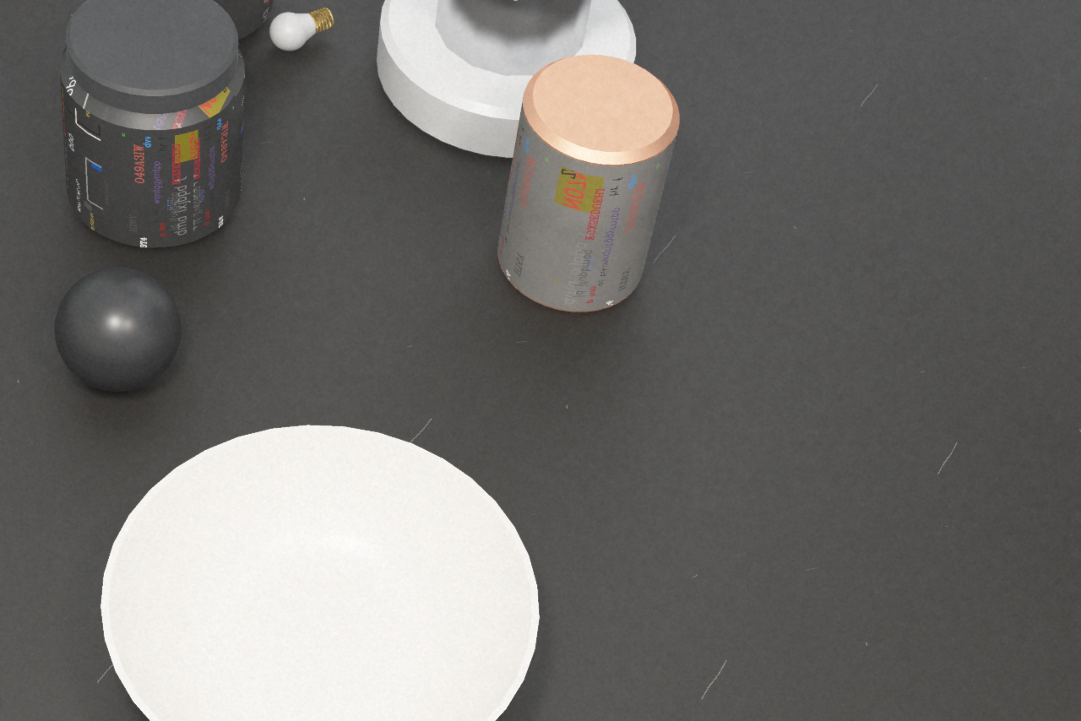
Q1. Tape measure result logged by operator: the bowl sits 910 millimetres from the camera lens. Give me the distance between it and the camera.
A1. You said it's 910 millimetres.

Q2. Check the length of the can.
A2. 126 millimetres.

